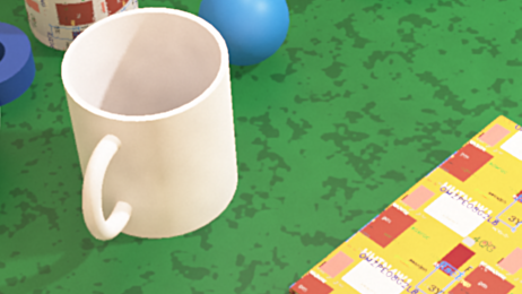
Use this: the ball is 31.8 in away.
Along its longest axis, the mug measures 5.1 in.
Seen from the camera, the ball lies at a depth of 31.8 in.
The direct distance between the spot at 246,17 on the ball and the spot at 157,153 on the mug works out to 5.6 in.
